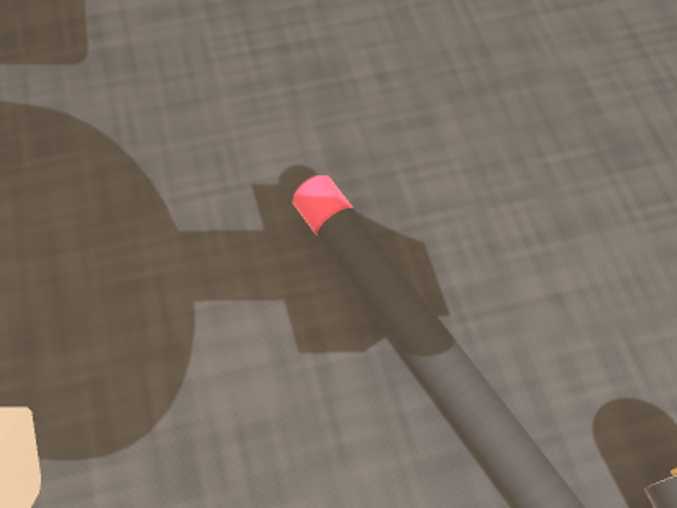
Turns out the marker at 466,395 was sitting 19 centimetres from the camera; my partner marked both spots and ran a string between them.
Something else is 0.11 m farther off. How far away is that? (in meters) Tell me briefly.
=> It works out to 0.3 m.
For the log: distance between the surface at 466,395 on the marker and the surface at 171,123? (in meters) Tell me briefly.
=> It comes to 0.136 m.
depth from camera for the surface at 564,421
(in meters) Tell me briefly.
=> The camera is 0.202 m from the surface at 564,421.
